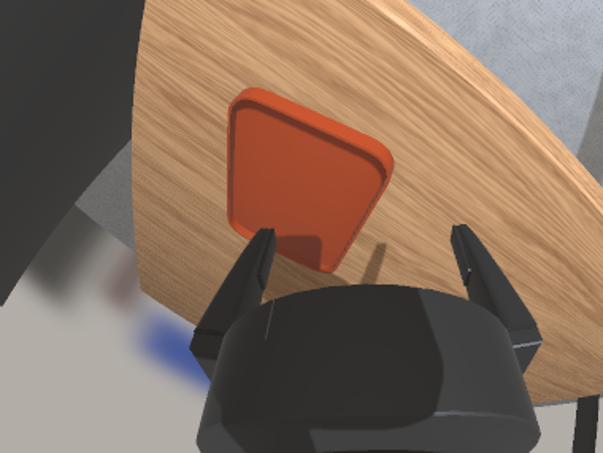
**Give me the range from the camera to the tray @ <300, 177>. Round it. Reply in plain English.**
The tray @ <300, 177> sits 27cm from the camera.

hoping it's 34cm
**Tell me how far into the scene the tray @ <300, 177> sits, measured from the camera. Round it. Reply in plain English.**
The tray @ <300, 177> is at a depth of 27cm.

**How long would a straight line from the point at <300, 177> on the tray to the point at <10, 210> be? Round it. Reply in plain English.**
Straight-line distance, the point at <300, 177> on the tray to the point at <10, 210>: 81cm.

